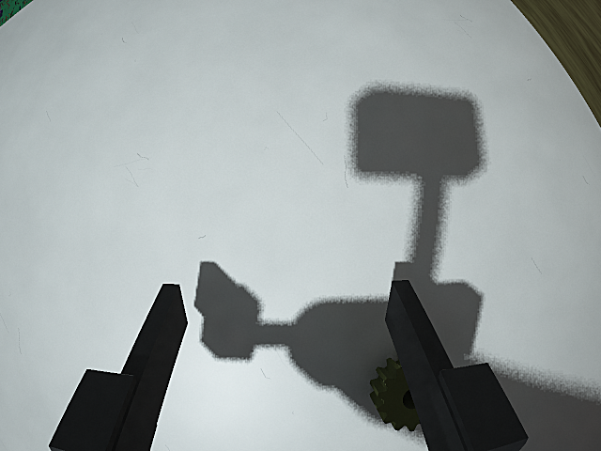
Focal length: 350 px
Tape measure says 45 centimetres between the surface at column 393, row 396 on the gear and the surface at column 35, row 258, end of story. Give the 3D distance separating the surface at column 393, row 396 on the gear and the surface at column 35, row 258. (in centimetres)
45 centimetres
